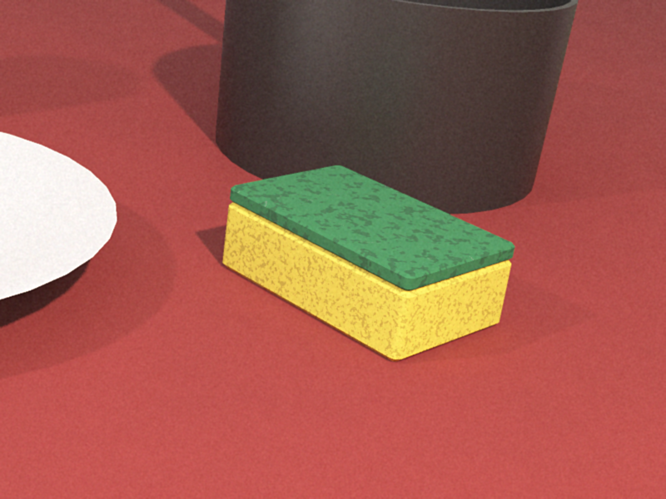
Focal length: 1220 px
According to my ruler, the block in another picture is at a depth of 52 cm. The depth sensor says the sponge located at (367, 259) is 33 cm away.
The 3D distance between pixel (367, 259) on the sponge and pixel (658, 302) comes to 12 cm.
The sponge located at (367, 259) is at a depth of 33 cm.
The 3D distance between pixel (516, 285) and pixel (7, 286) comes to 16 cm.
